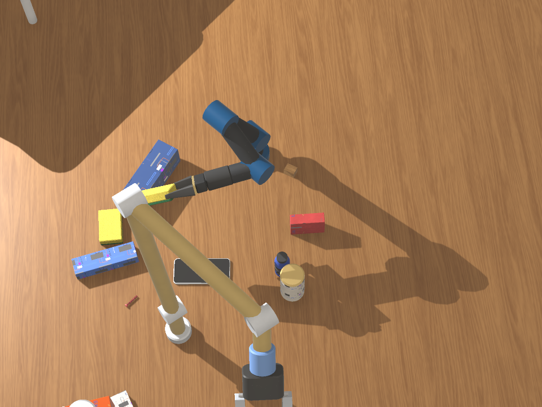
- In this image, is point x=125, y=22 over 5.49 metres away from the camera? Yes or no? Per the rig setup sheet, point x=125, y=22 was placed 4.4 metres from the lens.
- No.
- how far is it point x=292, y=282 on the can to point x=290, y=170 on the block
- 0.51 metres.
